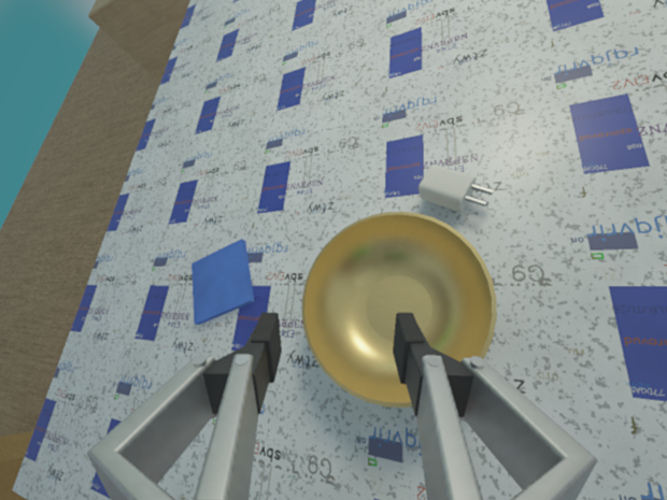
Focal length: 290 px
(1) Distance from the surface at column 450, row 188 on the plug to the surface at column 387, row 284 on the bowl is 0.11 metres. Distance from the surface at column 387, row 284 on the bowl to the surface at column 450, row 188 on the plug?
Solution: 0.11 metres
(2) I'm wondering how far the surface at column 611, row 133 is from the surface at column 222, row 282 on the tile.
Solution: Approx. 0.436 metres
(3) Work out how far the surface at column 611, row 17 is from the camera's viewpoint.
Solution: Approx. 0.3 metres
